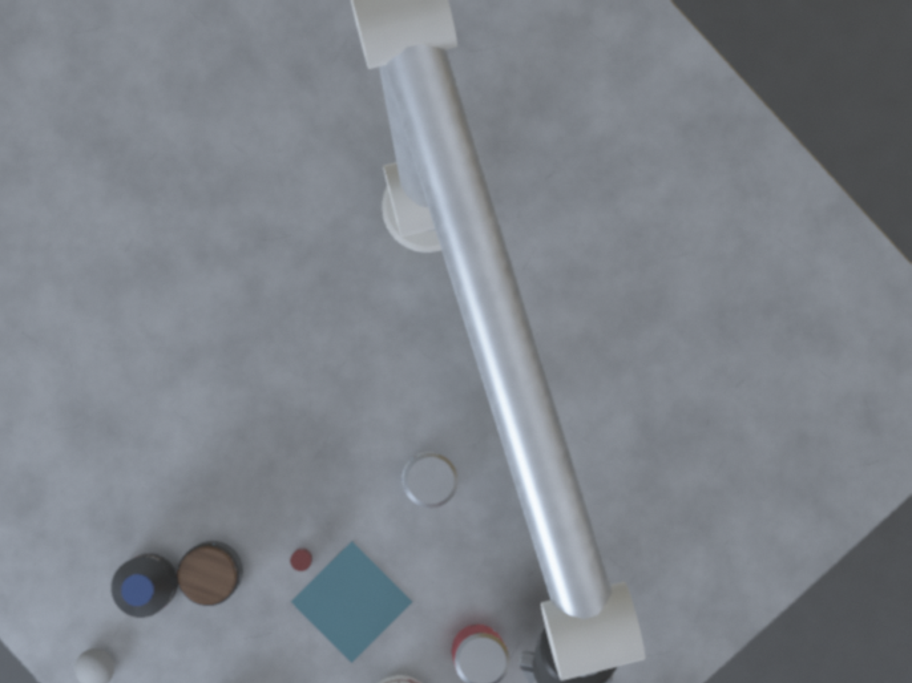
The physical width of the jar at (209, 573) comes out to 6 cm.
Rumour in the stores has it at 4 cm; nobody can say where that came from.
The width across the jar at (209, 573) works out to 6 cm.
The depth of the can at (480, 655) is 271 cm.
